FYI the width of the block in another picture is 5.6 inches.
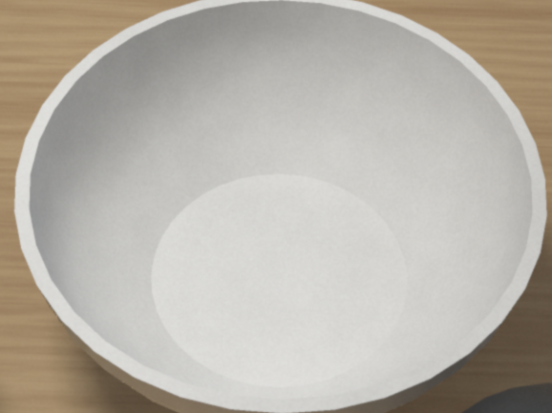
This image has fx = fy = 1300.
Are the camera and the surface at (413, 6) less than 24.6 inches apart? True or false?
True.
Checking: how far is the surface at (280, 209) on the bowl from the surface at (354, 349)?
Just about 1.7 inches.
